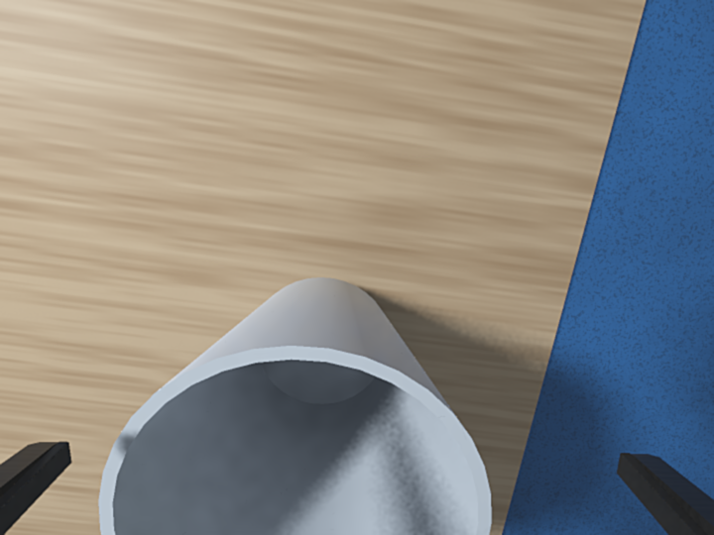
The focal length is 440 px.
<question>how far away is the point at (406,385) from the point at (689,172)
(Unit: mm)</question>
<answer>171 mm</answer>
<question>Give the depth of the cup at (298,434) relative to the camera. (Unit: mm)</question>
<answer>180 mm</answer>
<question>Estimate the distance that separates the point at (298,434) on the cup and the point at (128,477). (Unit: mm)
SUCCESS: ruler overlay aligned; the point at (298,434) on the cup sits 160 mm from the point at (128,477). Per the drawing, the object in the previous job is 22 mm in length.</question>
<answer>160 mm</answer>
